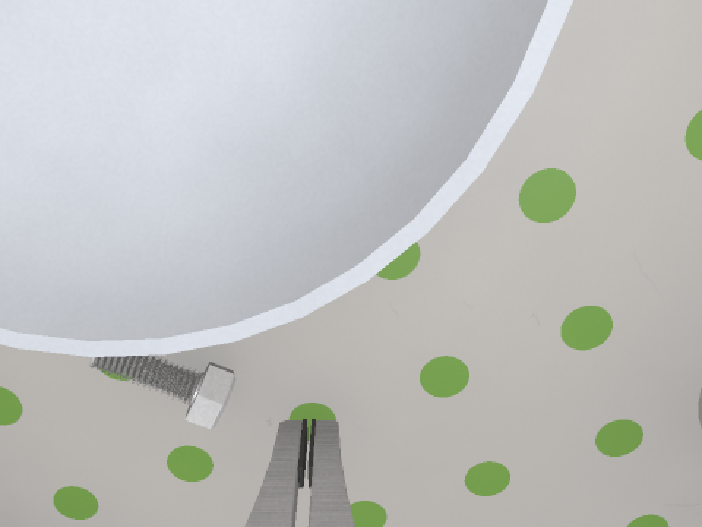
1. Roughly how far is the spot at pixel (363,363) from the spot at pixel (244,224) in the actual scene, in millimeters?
49
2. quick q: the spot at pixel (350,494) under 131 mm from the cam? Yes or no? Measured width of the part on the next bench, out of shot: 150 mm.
no
